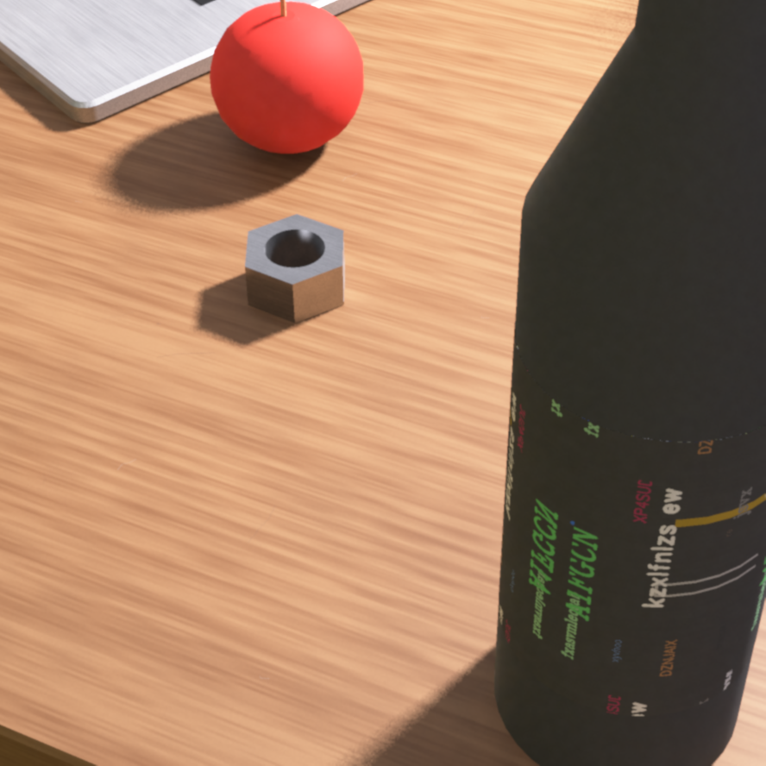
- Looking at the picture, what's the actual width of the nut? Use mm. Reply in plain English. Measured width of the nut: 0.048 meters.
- According to the information above, 48 mm.
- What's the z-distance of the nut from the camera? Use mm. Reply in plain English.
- That's 793 mm.
